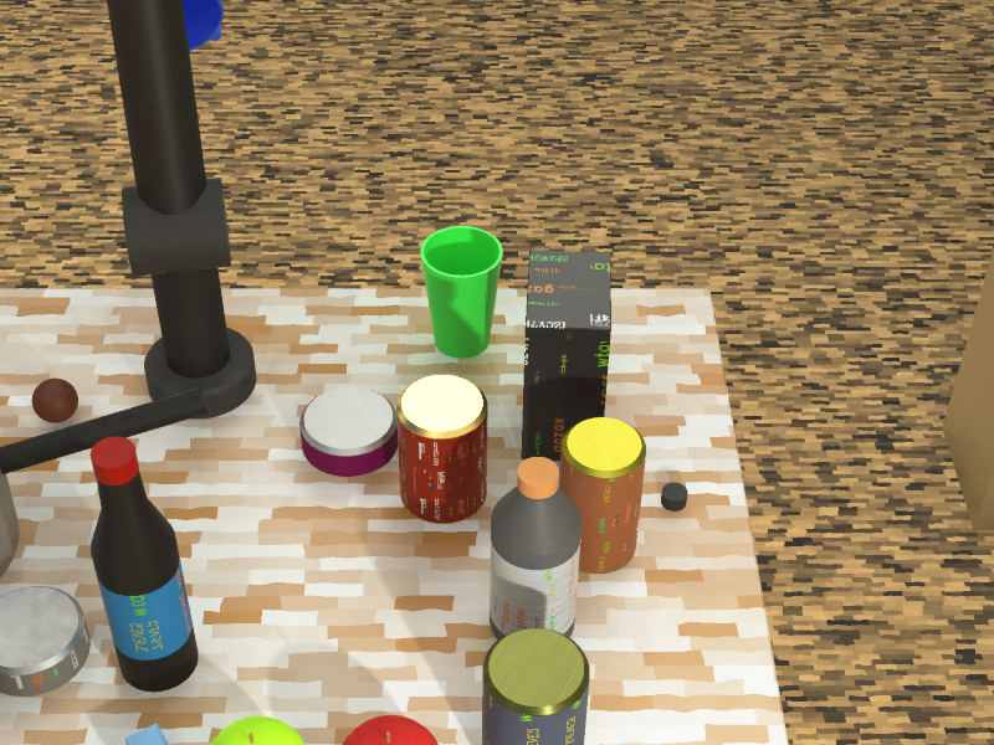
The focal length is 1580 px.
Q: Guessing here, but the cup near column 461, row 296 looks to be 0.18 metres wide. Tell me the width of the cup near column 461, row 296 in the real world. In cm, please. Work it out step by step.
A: Distance from the camera: about 142.6 cm
Opposite edges: (427, 297), (497, 286)
Span in the image = sqrt((497 - 427)^2 + (297 - 286)^2) = 71 px
True span = distance from the camera * span in the image / focal length = 142.6 * 71 / 1580 = 6.4 cm
